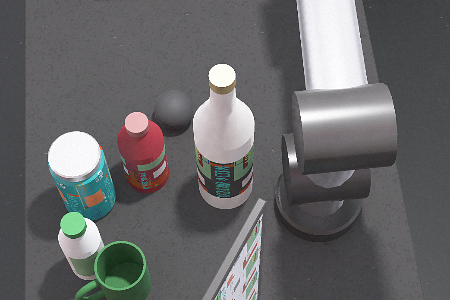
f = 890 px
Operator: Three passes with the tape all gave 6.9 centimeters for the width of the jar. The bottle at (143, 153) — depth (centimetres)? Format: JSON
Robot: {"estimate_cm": 115.6}
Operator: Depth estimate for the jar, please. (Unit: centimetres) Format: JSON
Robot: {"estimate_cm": 111.3}
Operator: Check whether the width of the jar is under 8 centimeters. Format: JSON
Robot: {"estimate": true}
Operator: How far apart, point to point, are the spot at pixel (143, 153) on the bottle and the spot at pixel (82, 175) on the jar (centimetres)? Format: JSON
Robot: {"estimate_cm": 8.7}
